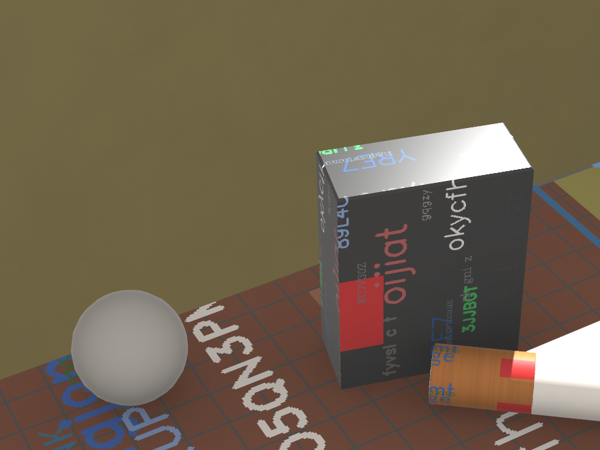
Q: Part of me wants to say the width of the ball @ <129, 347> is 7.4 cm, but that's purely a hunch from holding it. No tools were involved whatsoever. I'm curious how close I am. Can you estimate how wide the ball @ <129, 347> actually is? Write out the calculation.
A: Distance from the camera ≈ 45.7 cm
Endpoints: (71, 348), (187, 348)
Size in pixels = 187 - 71 = 116 px
Focal length ≈ 1350 px
Actual size = distance from the camera × size in pixels / focal length = 45.7 × 116 / 1350 = 3.9 cm
